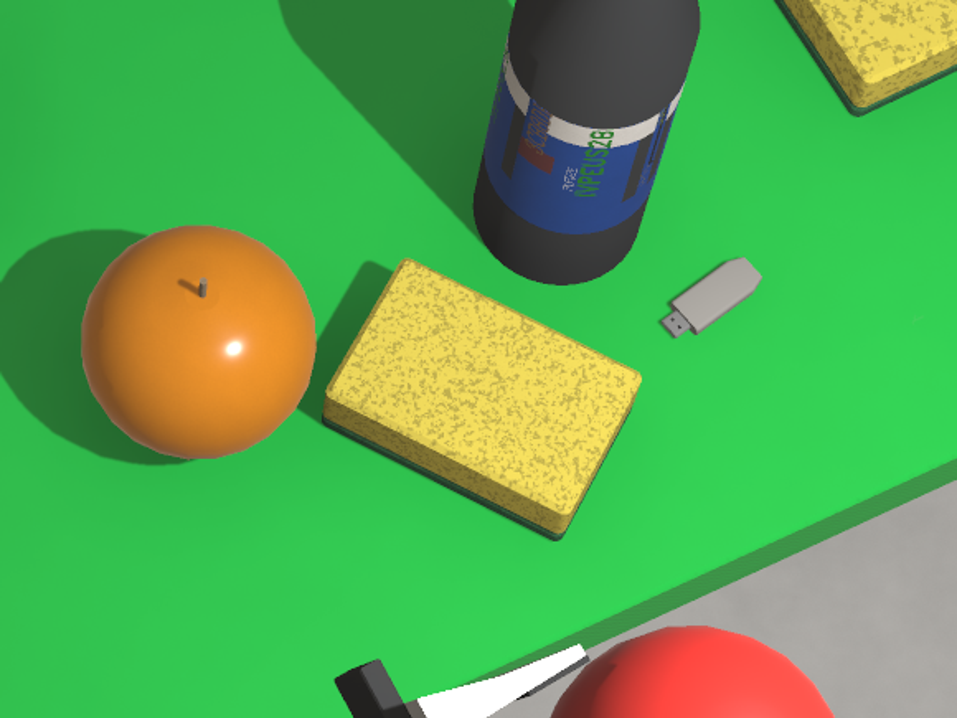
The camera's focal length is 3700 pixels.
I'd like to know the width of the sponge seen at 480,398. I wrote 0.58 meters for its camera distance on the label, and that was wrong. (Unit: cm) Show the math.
Depth: about 126.2 cm
Endpoints: (437, 481), (521, 314)
Size in pixels = sqrt((521 - 437)^2 + (481 - 314)^2) = 187 px
True size = depth * size in pixels / focal length = 126.2 * 187 / 3700 = 6.4 cm
